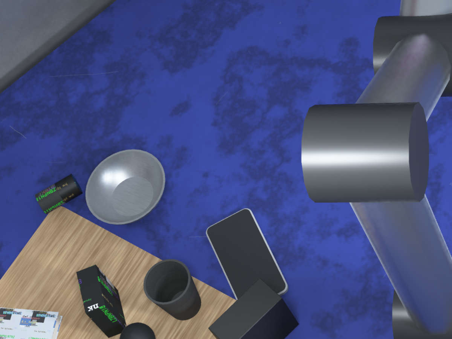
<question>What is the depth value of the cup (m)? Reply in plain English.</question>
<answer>Estimated at 2.02 metres.</answer>
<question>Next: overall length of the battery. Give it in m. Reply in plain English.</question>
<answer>It's about 0.06 metres long.</answer>
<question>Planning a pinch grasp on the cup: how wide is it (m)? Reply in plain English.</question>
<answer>Around 0.09 metres across.</answer>
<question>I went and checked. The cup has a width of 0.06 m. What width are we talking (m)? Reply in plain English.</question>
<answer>0.06 metres wide.</answer>
